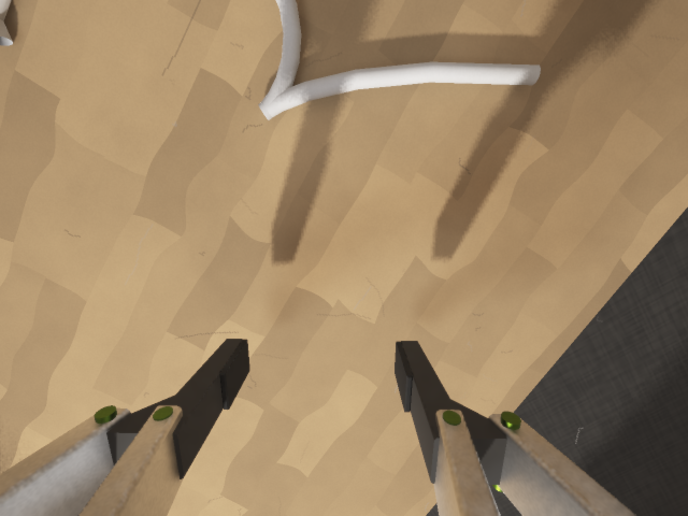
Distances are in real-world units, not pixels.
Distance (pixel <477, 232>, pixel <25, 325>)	0.219 meters
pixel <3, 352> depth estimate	0.142 meters
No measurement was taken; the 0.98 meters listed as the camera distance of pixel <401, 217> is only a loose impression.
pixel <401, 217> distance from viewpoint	0.13 meters
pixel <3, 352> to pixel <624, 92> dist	0.307 meters
